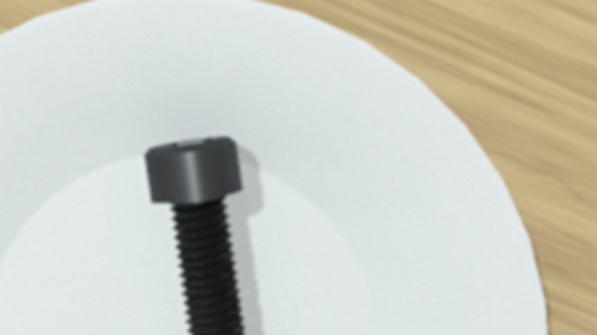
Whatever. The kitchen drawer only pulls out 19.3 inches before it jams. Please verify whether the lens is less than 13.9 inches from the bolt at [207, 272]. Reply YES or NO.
YES
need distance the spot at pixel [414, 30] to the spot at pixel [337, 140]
approximately 1.5 inches
